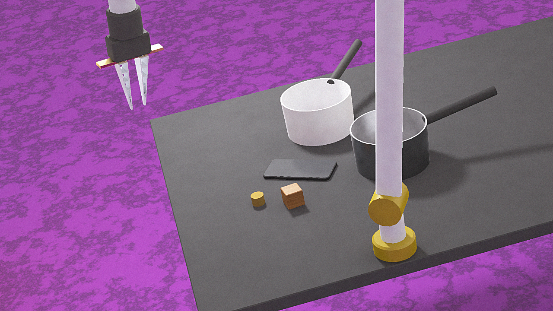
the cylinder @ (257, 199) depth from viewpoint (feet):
7
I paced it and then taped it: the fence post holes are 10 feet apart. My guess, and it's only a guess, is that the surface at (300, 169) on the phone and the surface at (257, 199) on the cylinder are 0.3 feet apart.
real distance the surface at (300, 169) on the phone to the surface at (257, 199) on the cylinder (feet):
0.5
